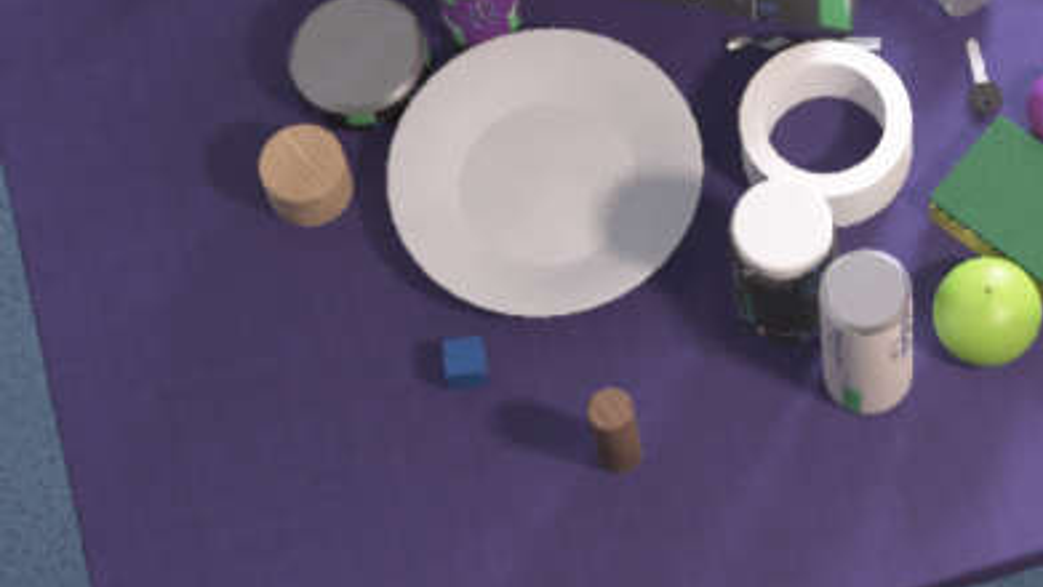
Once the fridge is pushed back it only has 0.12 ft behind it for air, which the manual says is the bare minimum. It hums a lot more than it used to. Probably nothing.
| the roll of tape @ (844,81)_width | 0.3 ft. |
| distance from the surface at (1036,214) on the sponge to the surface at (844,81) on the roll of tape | 0.5 ft. |
